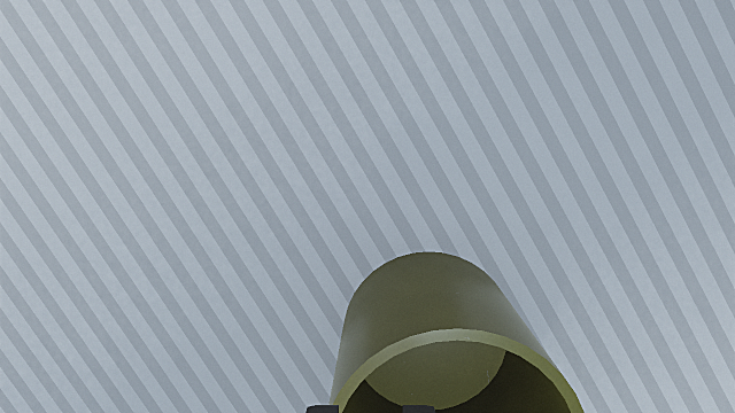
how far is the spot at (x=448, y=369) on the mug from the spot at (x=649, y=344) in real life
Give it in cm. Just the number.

8

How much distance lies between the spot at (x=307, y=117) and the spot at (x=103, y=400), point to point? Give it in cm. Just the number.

14.5

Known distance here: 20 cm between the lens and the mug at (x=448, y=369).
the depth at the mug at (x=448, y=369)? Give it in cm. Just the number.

20

